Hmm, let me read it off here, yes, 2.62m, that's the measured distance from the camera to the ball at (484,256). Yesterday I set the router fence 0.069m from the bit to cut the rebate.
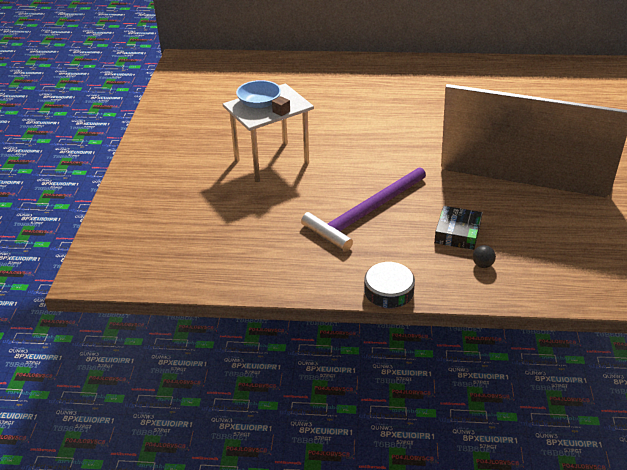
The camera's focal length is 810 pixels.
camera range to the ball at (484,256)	2.62m
